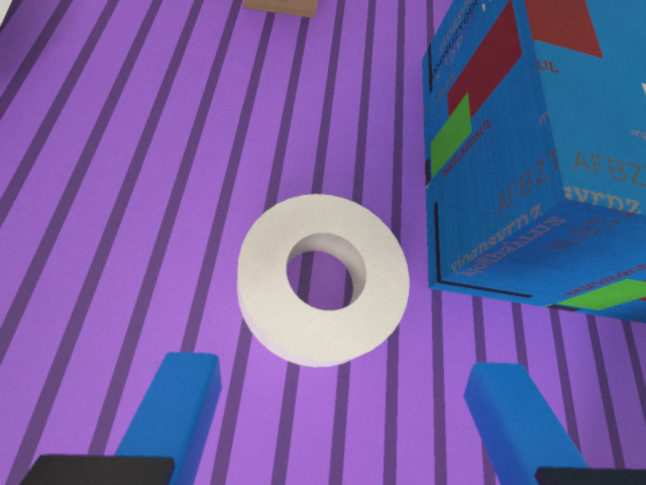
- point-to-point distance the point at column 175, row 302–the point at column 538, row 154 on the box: 13.7 centimeters
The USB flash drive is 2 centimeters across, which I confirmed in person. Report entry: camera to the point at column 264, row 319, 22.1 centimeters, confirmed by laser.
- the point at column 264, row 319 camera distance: 22.1 centimeters
